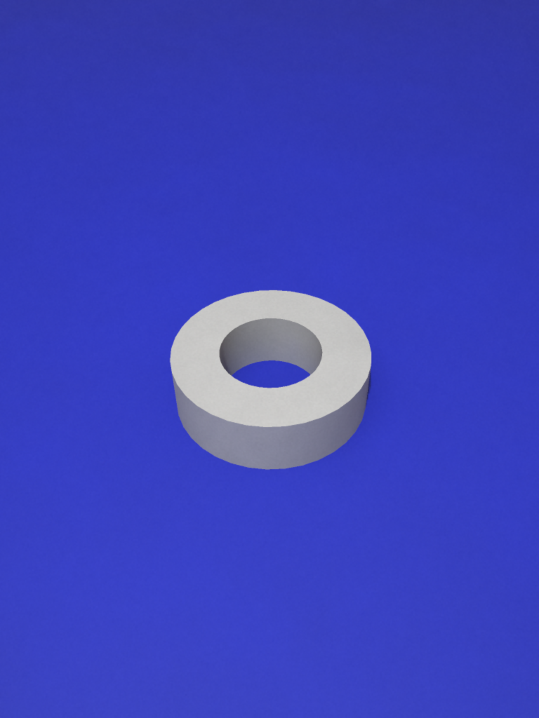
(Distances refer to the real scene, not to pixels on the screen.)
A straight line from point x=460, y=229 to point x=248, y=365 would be 12.4 cm long.
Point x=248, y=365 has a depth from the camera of 22.9 cm.
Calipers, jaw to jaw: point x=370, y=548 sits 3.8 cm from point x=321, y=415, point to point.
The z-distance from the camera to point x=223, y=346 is 21.2 cm.
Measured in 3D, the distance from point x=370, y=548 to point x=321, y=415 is 3.8 cm.
